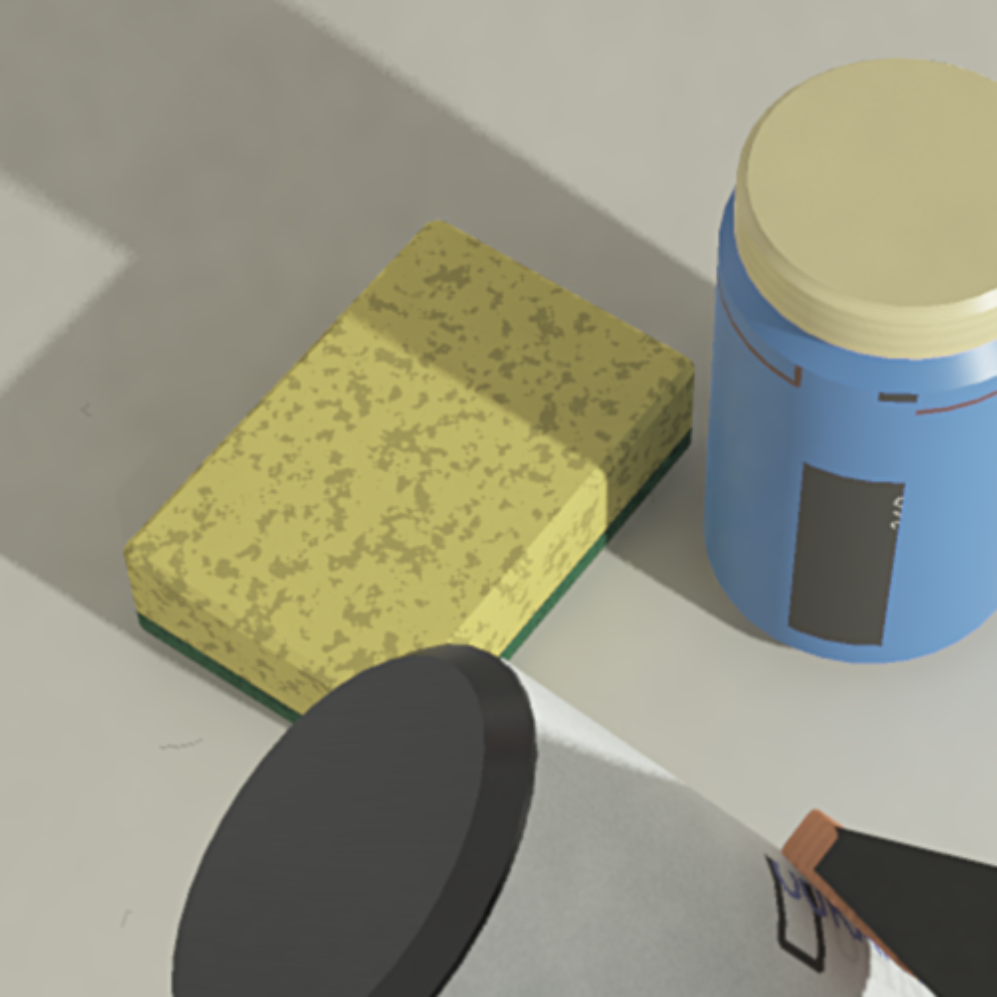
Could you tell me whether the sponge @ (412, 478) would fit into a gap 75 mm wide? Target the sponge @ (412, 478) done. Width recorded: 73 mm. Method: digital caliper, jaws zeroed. yes
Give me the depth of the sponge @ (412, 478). 648 mm
